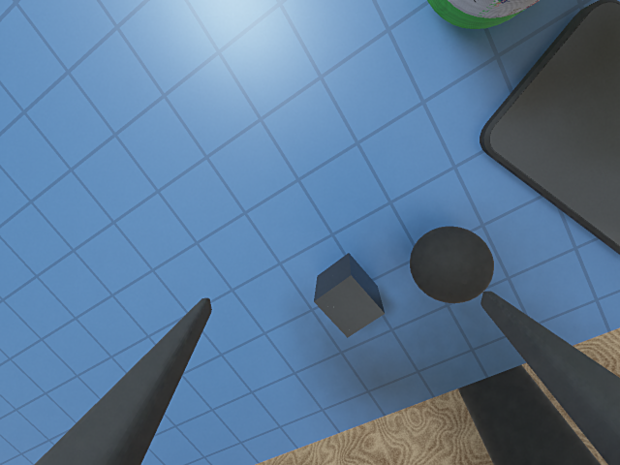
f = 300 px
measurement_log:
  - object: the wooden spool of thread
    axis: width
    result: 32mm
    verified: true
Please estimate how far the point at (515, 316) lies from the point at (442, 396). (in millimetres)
541
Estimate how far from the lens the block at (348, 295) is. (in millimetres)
158
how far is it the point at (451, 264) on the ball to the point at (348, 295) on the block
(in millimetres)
52
